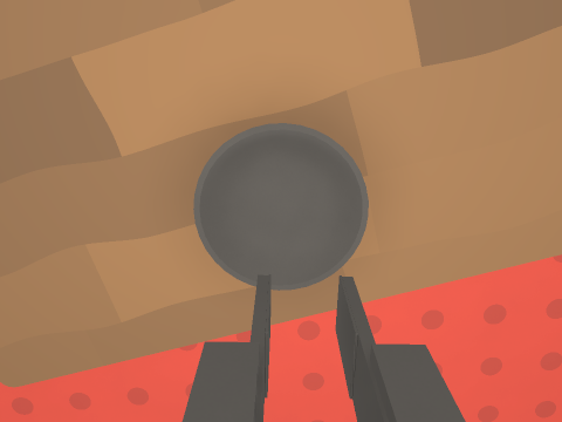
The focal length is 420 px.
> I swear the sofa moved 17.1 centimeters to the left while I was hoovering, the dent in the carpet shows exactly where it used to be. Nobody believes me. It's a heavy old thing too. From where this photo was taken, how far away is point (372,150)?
~22 centimeters
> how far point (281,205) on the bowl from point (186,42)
~9.4 centimeters
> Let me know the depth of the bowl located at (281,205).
~22.5 centimeters
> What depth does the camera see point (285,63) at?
~20.7 centimeters
